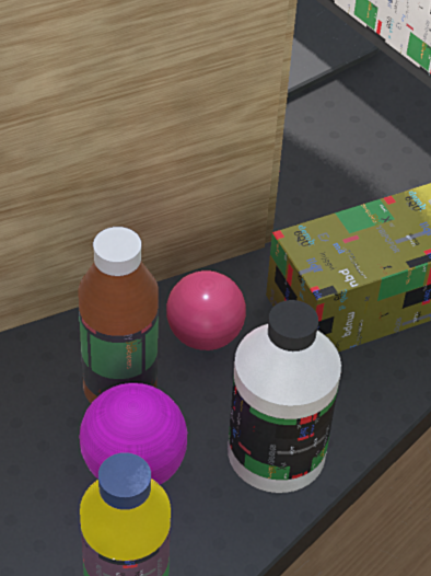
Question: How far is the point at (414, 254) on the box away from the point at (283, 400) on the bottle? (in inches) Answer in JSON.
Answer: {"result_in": 7.2}

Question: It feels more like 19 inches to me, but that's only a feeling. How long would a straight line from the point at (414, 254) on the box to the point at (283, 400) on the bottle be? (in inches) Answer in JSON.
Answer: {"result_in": 7.2}

